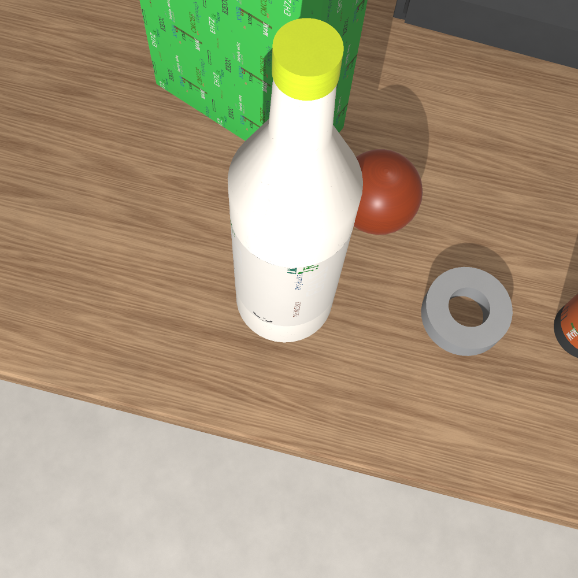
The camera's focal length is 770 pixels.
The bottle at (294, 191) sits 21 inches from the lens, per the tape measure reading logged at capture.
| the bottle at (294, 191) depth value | 21 inches. |
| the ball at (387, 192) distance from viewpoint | 30.5 inches. |
